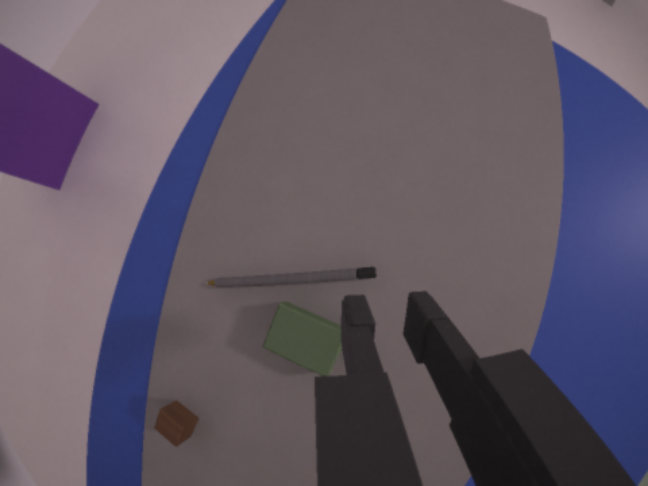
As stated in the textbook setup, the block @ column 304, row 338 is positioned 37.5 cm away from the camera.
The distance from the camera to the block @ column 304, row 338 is 37.5 cm.
